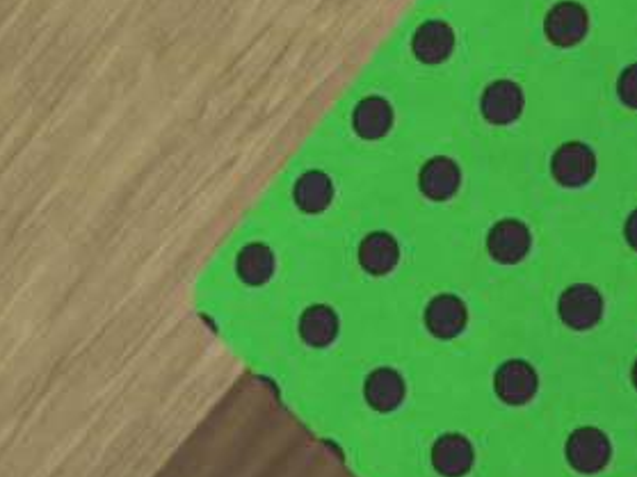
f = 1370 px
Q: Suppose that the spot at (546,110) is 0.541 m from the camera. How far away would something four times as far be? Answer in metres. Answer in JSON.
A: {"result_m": 2.164}
